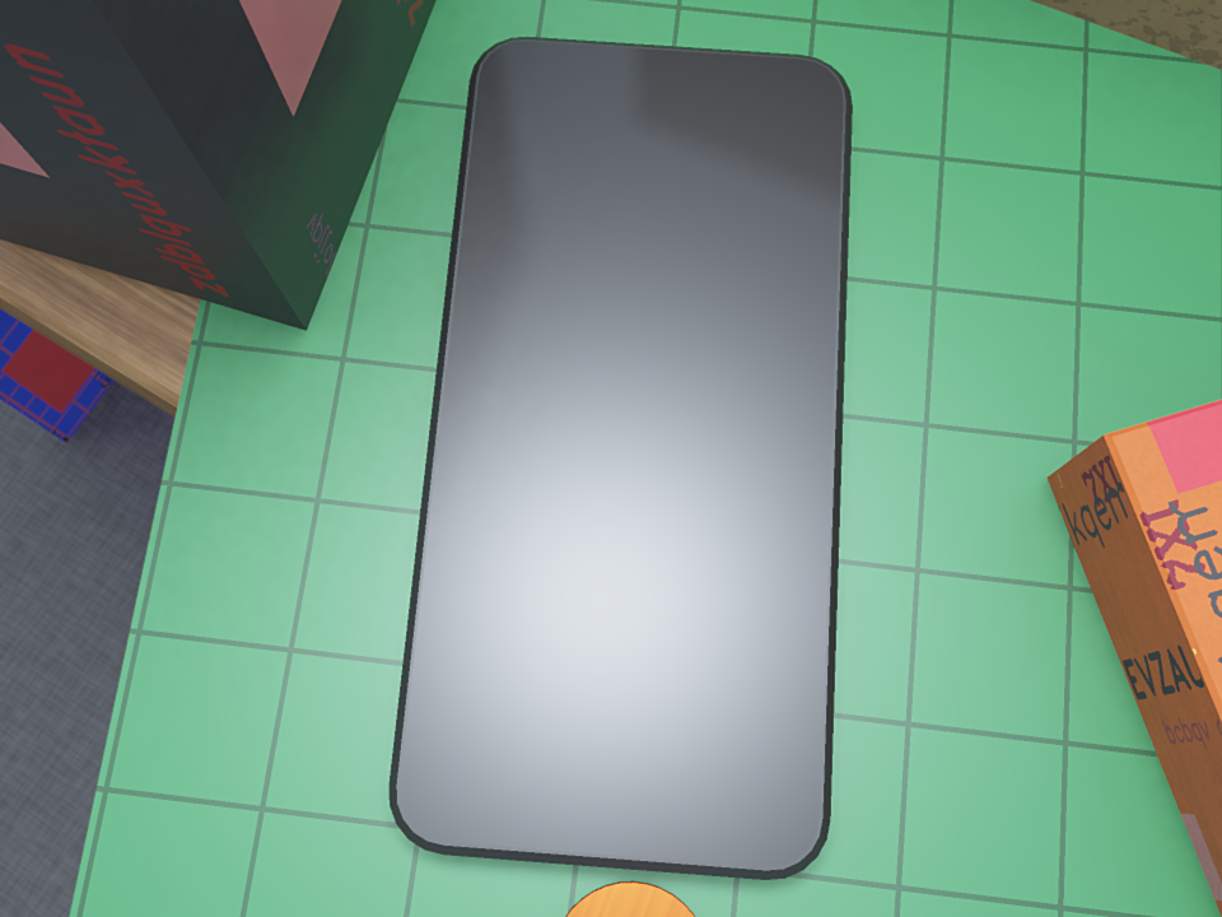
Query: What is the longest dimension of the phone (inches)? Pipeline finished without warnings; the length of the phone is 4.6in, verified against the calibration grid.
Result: The overall length of the phone works out to 4.6in.
